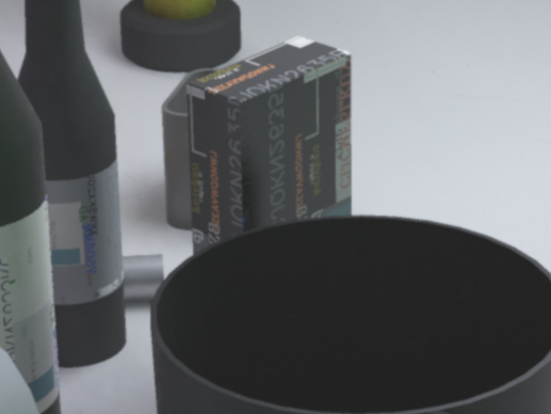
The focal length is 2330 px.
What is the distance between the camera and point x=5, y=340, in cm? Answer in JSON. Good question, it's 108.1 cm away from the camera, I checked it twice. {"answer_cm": 108.1}
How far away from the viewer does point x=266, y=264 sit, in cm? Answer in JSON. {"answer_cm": 113.2}
